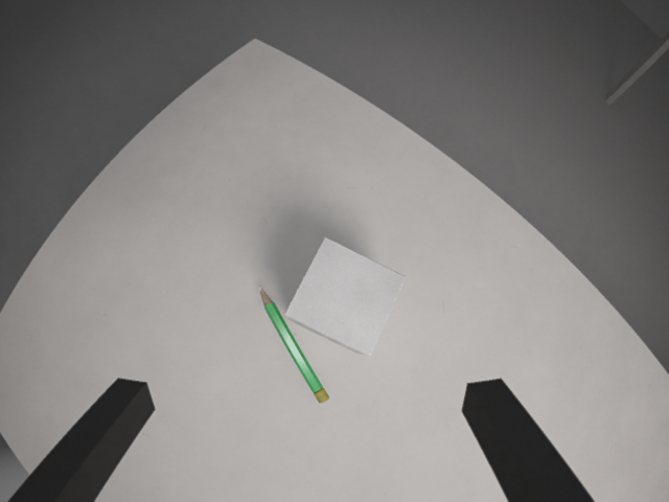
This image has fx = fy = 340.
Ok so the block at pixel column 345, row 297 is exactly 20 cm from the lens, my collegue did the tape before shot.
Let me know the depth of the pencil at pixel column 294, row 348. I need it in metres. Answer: approx. 0.237 meters
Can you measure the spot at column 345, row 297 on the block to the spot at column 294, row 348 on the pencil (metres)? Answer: approx. 0.068 meters
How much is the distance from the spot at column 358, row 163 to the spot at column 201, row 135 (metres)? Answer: approx. 0.151 meters
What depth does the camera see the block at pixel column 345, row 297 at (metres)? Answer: 0.2 meters
